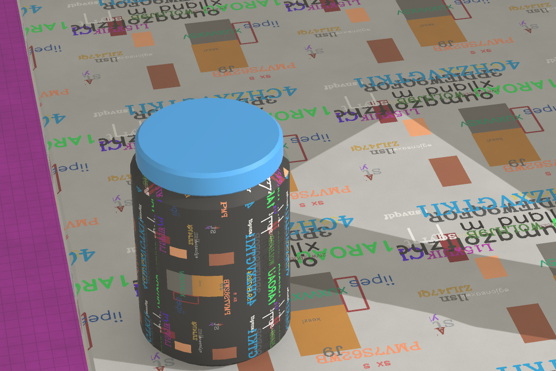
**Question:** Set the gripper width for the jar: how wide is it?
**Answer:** 87 mm, roughly.

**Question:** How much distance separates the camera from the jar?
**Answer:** Looks like 954 mm.

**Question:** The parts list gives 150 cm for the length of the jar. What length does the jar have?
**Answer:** It looks closer to 152 mm, so I'd double-check that 150 cm.

